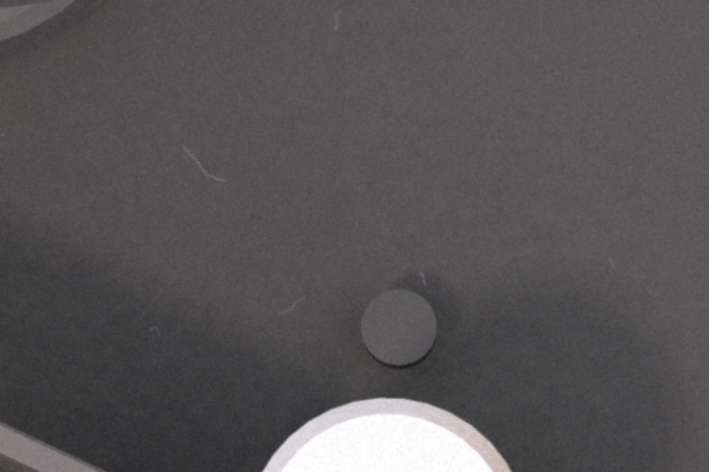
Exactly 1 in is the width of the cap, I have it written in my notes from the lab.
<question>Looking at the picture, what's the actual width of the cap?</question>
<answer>1 in</answer>
